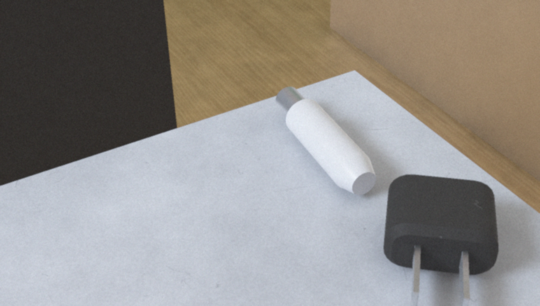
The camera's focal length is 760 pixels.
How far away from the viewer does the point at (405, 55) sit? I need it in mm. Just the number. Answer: 1581
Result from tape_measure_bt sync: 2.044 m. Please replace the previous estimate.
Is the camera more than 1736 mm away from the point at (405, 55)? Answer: Yes.
